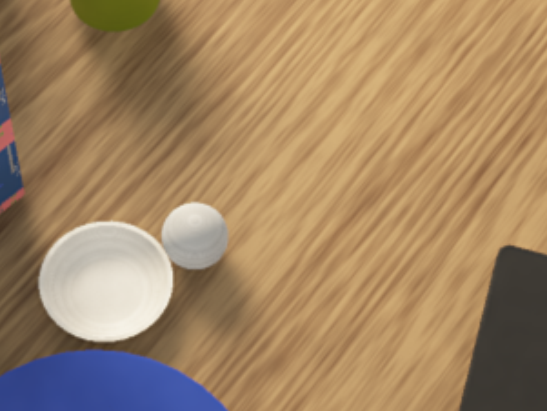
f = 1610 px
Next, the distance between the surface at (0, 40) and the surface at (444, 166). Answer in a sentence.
A straight line from the surface at (0, 40) to the surface at (444, 166) would be 32.2 cm long.
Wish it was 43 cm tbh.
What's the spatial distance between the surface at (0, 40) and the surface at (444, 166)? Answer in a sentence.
Between the surface at (0, 40) and the surface at (444, 166), the distance is 32.2 cm.
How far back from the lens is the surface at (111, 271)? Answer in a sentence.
The range from the camera to the surface at (111, 271) is 103.7 cm.
